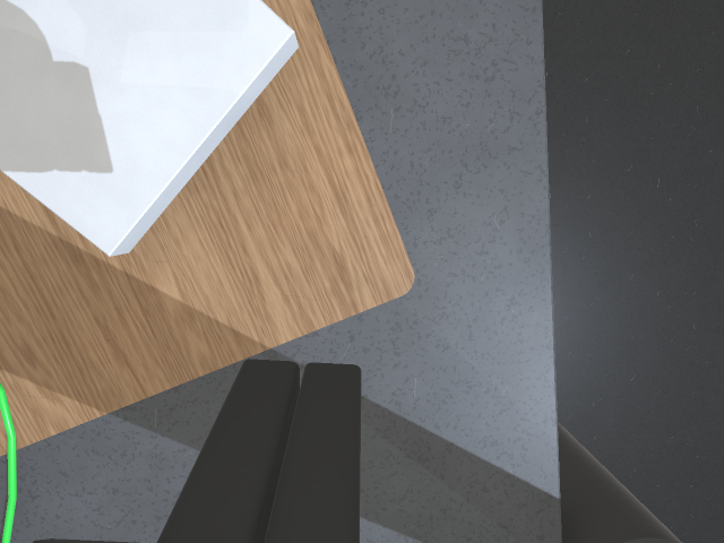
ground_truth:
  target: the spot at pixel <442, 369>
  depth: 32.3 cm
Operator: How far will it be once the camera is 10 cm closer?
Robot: 22.3 cm
